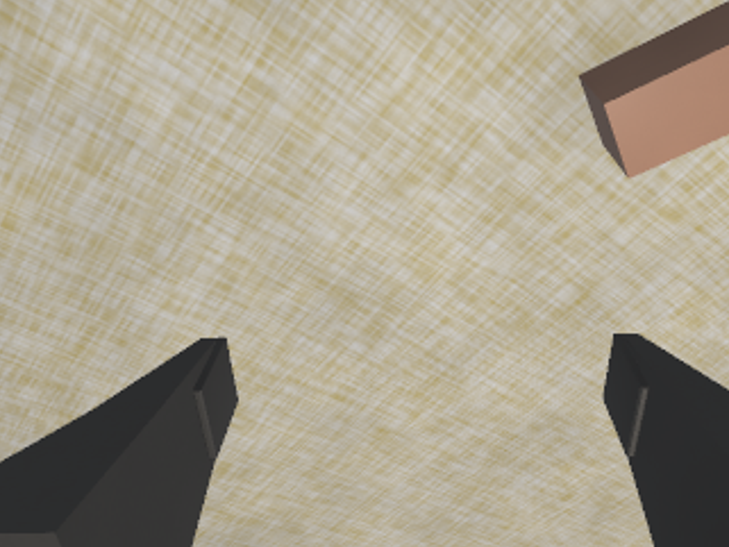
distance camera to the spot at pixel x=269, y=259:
0.266 m
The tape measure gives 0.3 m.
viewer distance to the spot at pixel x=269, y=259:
0.3 m
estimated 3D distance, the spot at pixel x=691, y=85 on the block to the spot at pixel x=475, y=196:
0.103 m
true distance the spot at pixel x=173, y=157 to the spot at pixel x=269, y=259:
0.067 m
